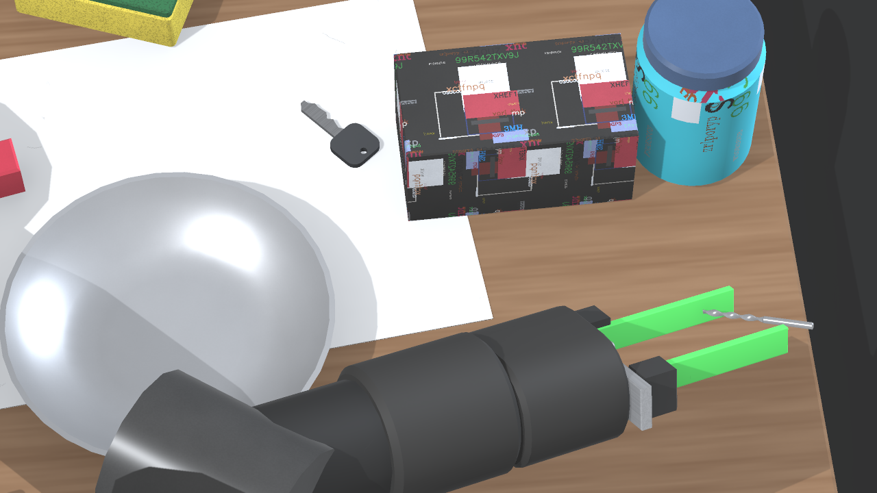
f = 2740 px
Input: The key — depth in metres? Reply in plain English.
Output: The distance from the camera to the key is 1.5 m.
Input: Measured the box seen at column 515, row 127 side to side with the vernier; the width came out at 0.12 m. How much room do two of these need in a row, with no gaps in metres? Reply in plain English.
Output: It works out to 0.24 m.
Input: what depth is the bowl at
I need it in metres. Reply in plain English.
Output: The camera sees the bowl at a depth of 1.39 m.
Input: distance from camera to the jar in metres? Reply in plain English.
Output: The camera depth at the jar is 1.35 m.
